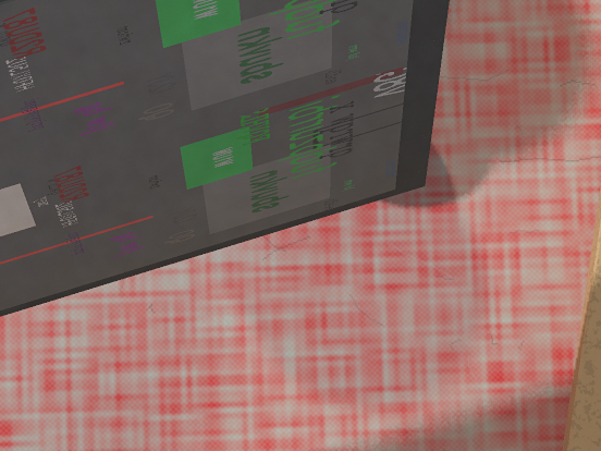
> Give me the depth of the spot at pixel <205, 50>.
82.1 centimetres
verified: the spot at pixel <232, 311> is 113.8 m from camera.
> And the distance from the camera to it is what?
Roughly 113.8 centimetres. The 113.8 m figure must have the wrong number or unit.
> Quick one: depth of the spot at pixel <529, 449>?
112.9 centimetres
